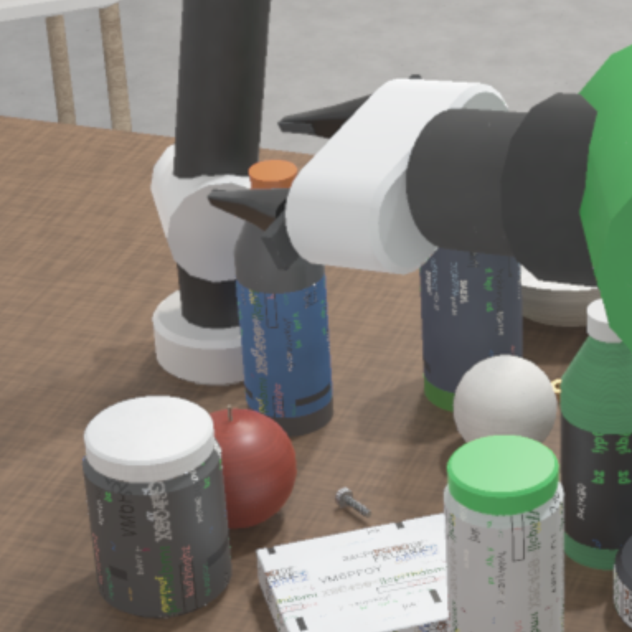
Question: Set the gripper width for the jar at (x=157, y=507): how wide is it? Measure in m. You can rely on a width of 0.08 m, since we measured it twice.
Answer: 0.08 m

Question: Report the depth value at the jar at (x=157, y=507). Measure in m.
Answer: Around 1.35 m

